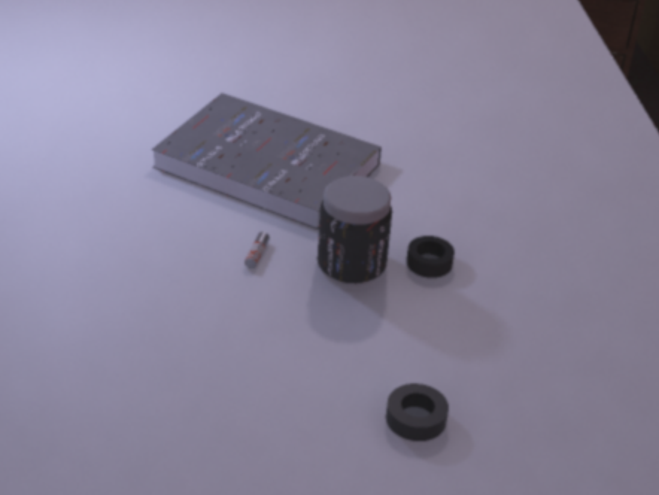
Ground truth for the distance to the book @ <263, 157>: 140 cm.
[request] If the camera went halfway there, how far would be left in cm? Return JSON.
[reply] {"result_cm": 70}
